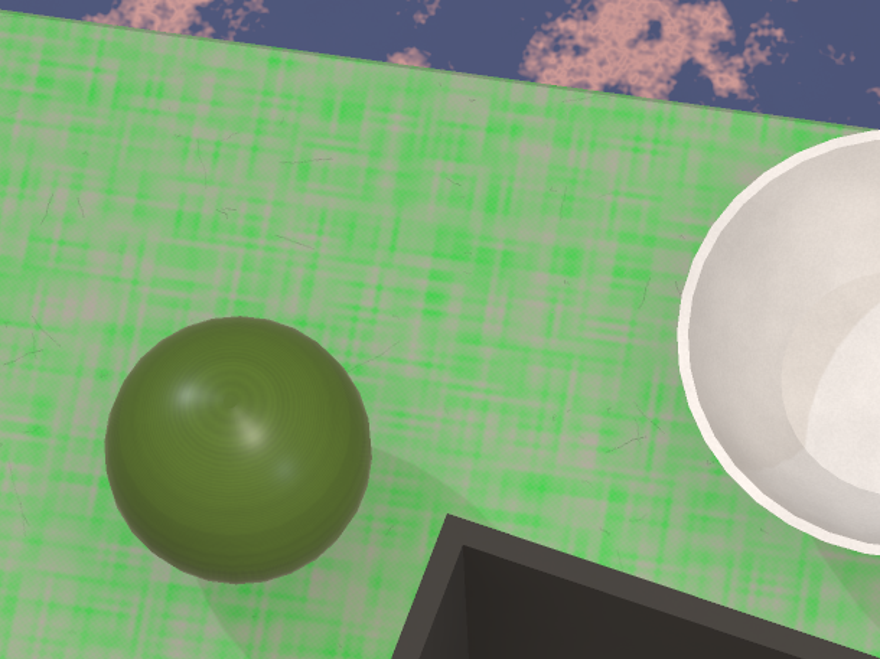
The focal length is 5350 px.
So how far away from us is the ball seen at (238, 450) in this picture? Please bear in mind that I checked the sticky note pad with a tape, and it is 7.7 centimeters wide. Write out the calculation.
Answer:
Real size ≈ 7.2 cm
Endpoints: (144, 356), (332, 544)
Size in pixels = √((332 − 144)² + (544 − 356)²) = 266 px
Depth = focal length × real size ÷ size in pixels = 5350 × 7.2 ÷ 266 = 144.8 cm
